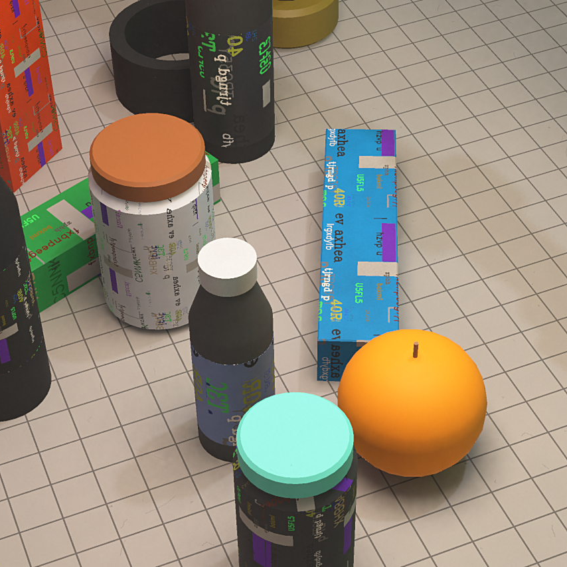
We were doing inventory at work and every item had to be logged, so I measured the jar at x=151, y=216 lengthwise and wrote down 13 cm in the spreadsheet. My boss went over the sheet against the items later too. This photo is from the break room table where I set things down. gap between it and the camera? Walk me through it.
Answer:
Actual size = 13.0 cm (from the question)
Edges: (141, 113), (168, 328)
Size in pixels = sqrt((168 - 141)^2 + (328 - 113)^2) = 217 px
Focal length ≈ 1400 px
Depth = focal length * actual size / size in pixels = 1400 * 13.0 / 217 = 83.9 cm
